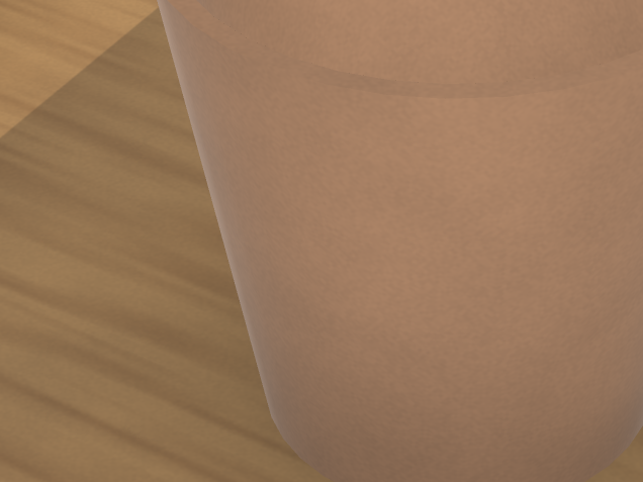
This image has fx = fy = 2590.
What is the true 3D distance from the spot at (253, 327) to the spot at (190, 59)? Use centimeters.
4.9
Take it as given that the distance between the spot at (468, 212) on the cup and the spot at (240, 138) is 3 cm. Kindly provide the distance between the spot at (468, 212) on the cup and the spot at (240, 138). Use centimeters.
3
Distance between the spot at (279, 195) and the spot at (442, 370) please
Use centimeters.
3.2
